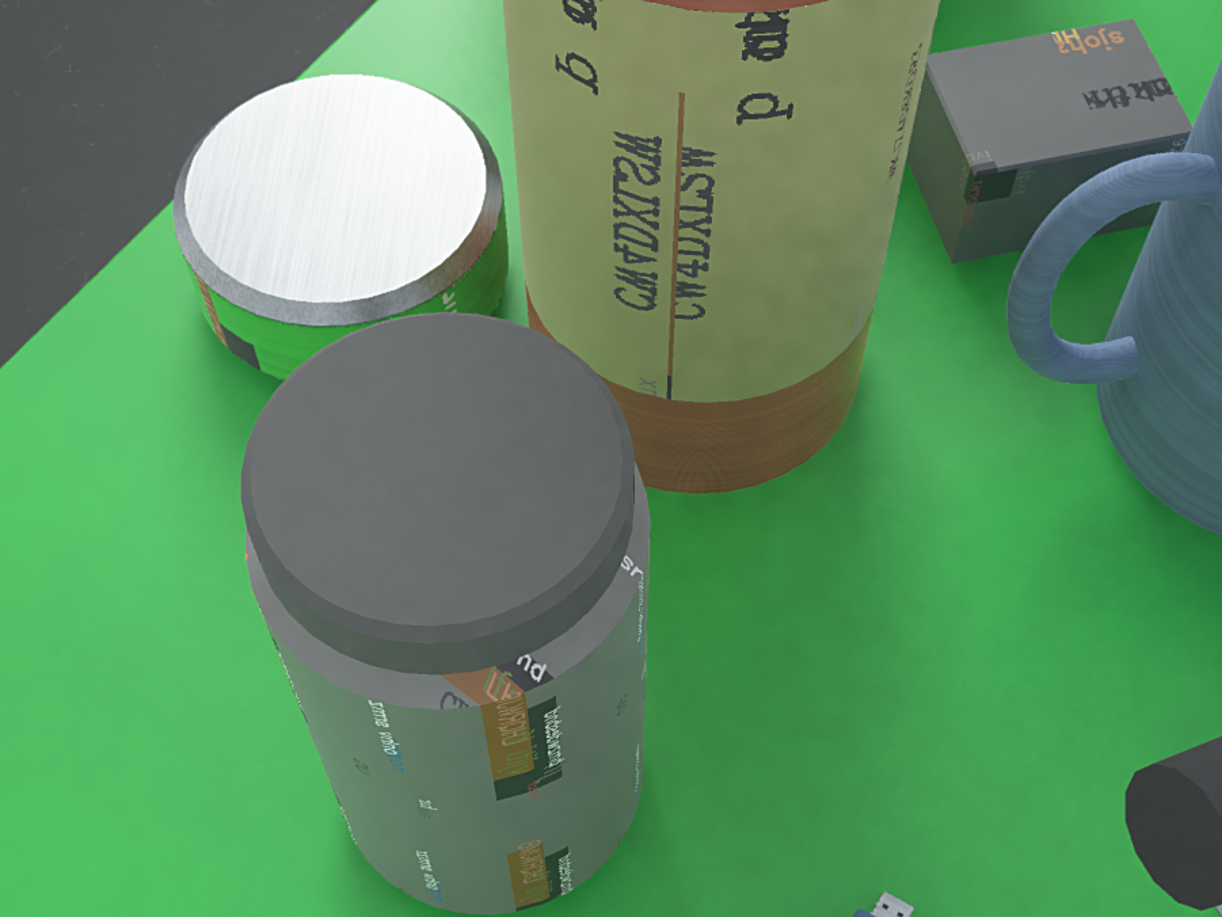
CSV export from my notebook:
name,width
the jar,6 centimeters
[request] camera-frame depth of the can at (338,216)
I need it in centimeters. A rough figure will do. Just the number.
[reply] 39
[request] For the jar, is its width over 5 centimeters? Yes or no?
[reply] Yes
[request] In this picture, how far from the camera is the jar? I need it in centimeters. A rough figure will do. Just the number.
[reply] 24
